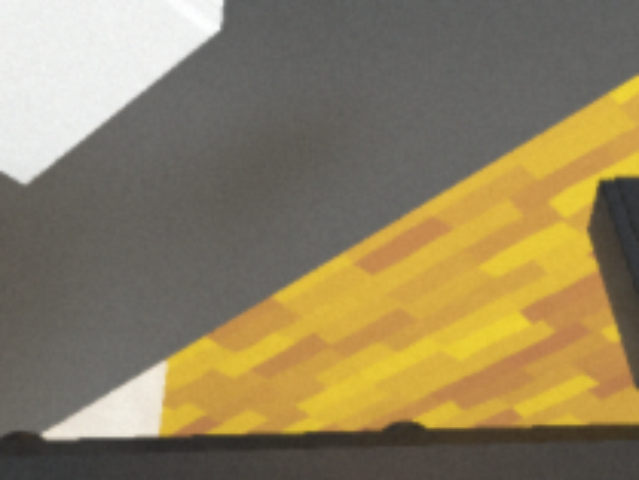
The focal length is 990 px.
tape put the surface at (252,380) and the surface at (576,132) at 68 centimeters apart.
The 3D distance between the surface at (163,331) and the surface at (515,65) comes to 10.5 centimeters.
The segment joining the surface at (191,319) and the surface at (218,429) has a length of 152.2 centimeters.
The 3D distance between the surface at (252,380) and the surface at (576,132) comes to 68 centimeters.
